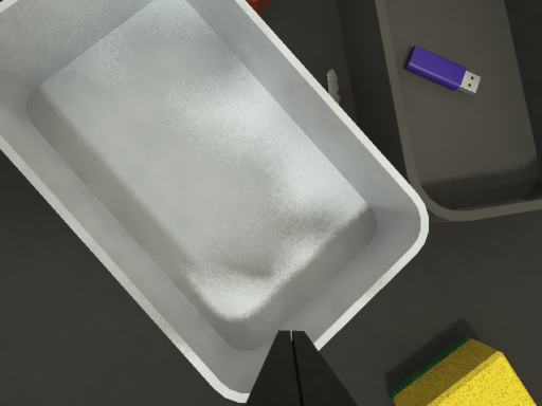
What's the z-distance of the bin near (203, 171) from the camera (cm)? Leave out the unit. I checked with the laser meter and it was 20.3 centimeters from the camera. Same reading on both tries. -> 20.3
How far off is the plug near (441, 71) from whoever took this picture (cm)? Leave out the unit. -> 21.5
